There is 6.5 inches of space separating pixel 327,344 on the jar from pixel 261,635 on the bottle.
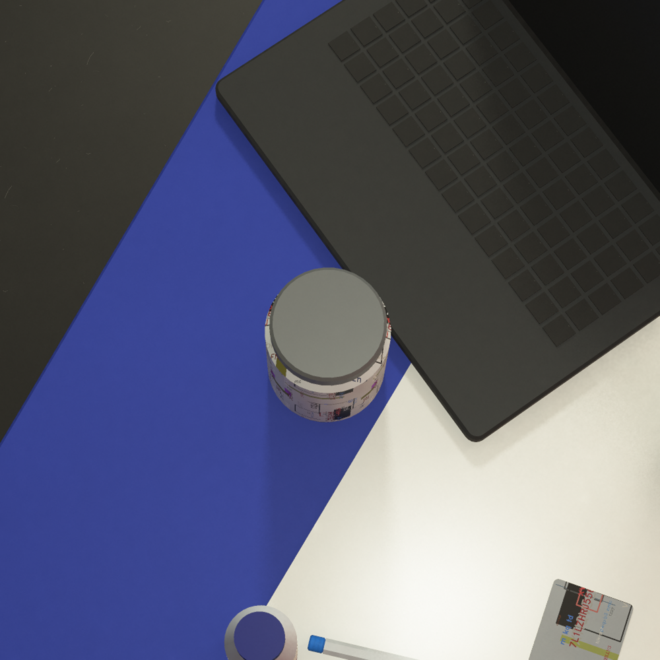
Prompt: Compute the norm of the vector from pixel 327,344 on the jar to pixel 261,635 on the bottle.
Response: 6.5 inches.

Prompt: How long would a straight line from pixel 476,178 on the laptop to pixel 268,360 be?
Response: 7.4 inches.

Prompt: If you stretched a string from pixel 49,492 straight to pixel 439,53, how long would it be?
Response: 14.5 inches.

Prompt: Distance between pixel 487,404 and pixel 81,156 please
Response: 37.8 inches.

